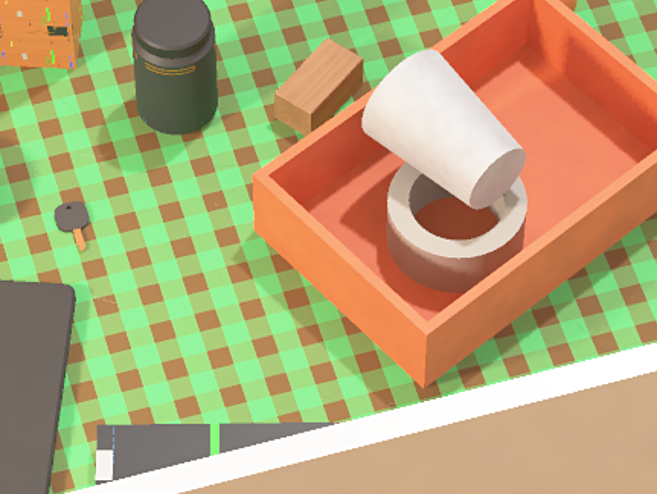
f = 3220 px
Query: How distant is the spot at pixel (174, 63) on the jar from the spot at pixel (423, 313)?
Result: 0.9 feet.
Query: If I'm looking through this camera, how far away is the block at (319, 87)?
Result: 8.5 feet.
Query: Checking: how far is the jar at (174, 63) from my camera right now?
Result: 8.3 feet.
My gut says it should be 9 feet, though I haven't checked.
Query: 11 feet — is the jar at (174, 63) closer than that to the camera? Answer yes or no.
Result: Yes.
